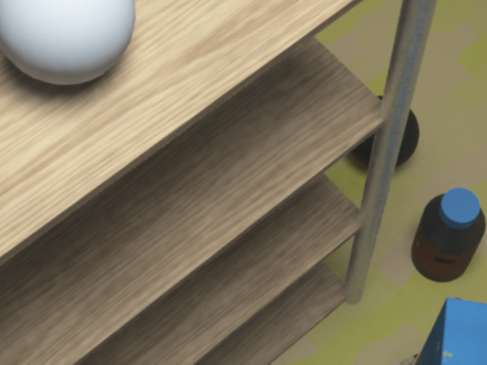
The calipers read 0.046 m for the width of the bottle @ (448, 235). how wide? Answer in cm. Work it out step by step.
Real size ~ 4.6 cm, as given
No estimate is needed, so the answer is 4.6 cm.
